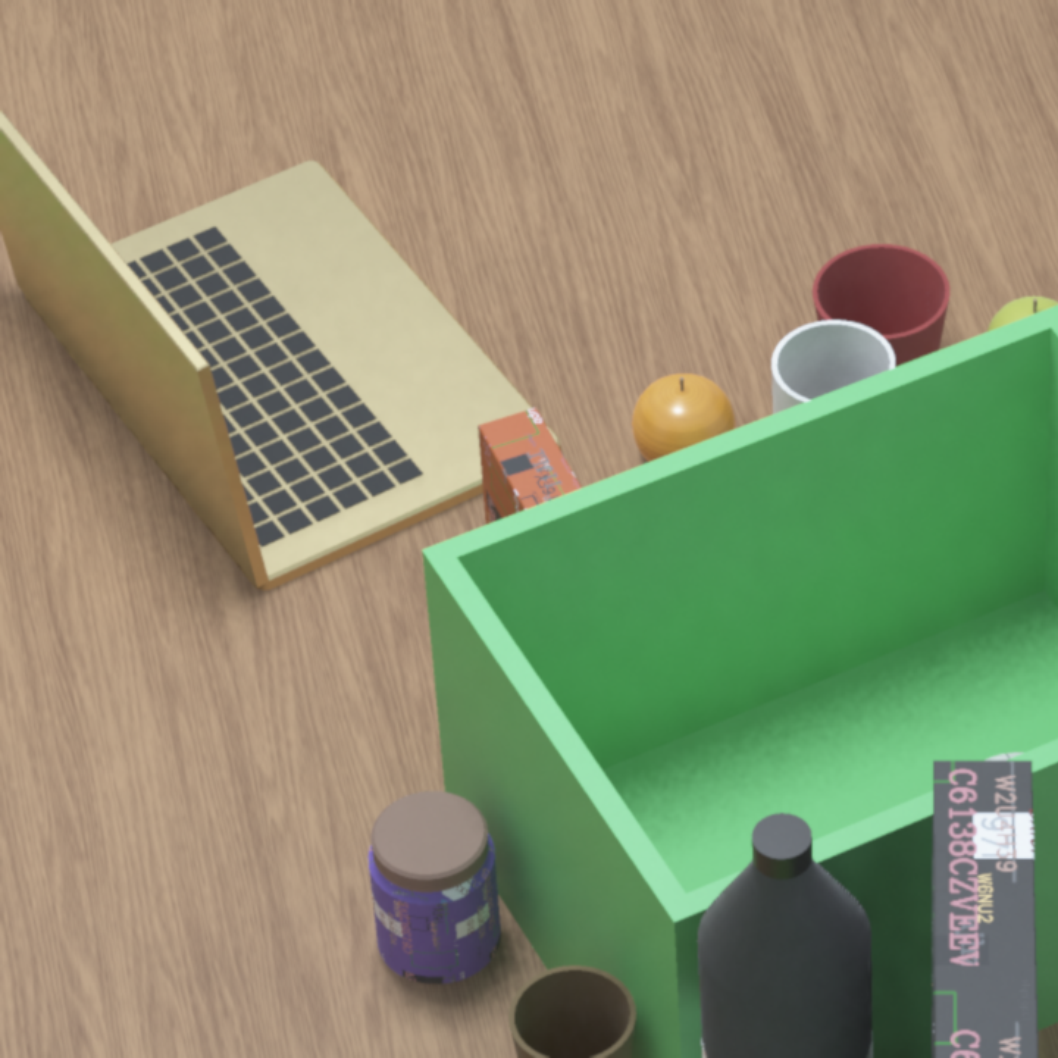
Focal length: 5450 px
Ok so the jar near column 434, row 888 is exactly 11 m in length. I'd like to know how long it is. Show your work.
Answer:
11 m can't be right, so I'll go by the picture.
Distance from the camera ≈ 300.8 cm
Endpoints: (425, 793), (442, 981)
Span in pixels = sqrt((442 - 425)^2 + (981 - 793)^2) = 189 px
Real span = distance from the camera * span in pixels / focal length = 300.8 * 189 / 5450 = 10.4 cm
